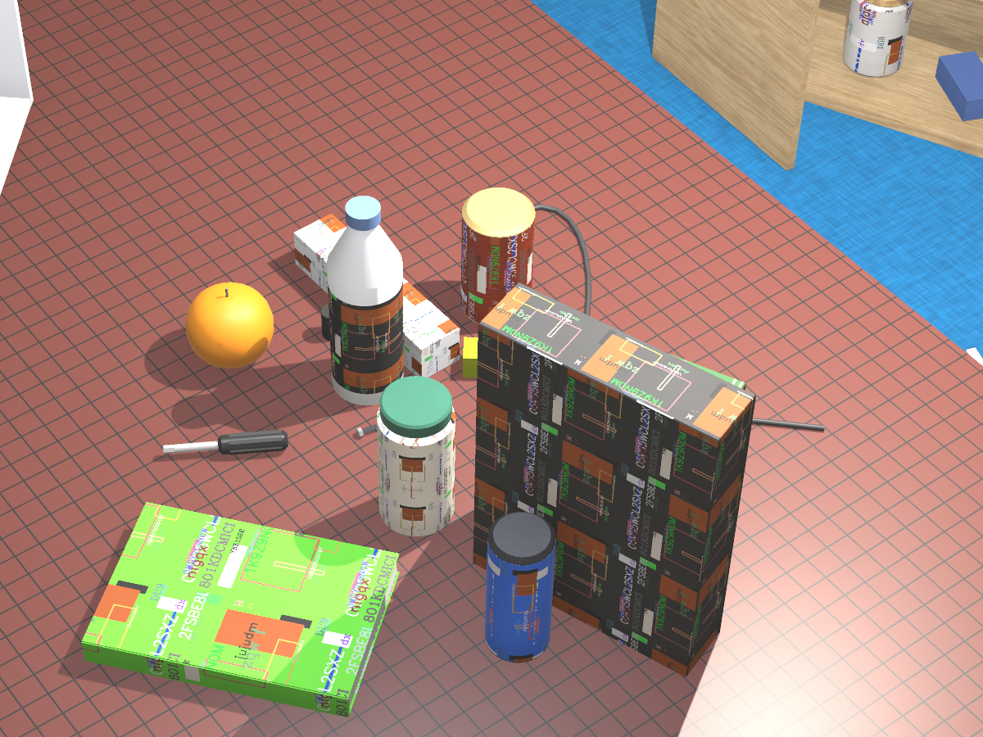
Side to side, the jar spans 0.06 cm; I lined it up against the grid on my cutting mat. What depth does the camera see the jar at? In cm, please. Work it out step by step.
0.06 cm can't be right, so I'll go by the picture.
True span ≈ 6.3 cm
Edges: (378, 456), (454, 456)
Span in the image = 454 − 378 = 76 px
Focal length ≈ 2240 px
Distance from the camera = focal length × true span ÷ span in the image = 2240 × 6.3 ÷ 76 = 185.7 cm
